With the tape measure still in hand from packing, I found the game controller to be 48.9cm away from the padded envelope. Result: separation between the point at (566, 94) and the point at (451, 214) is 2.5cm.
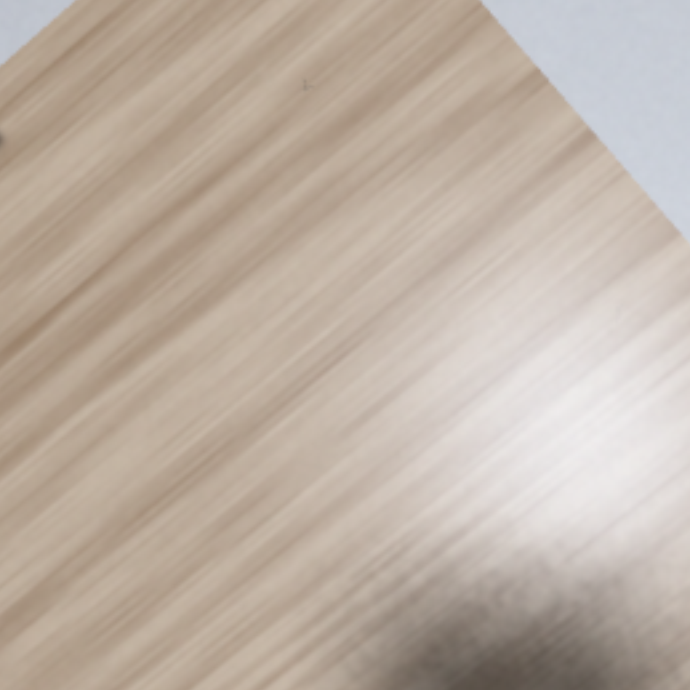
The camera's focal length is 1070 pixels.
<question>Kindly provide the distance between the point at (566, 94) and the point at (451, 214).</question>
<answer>2.5cm</answer>
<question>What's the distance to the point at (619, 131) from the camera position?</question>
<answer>16.6cm</answer>
